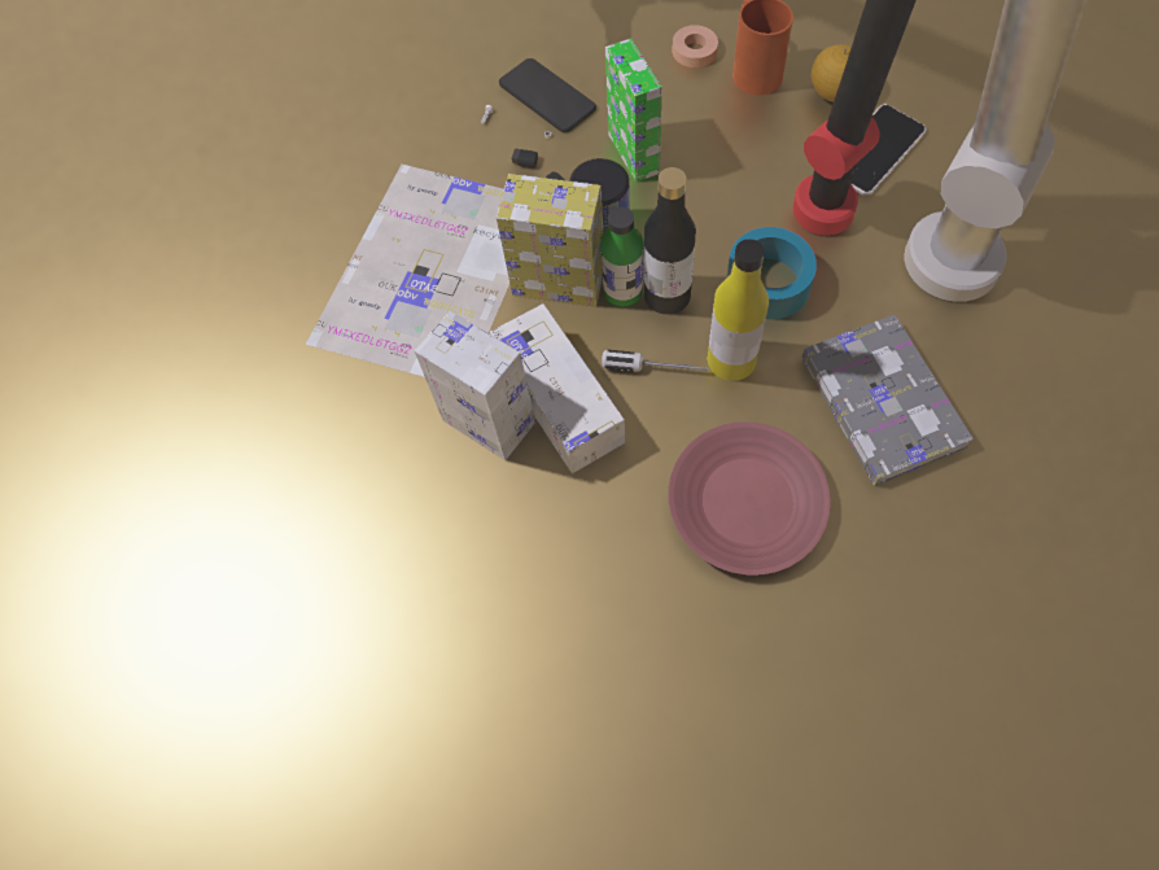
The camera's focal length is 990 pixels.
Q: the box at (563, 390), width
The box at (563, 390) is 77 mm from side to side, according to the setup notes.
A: 77 mm
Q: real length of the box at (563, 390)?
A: approx. 191 mm
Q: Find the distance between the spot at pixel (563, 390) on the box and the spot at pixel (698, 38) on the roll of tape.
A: approx. 639 mm
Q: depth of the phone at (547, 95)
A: approx. 1414 mm
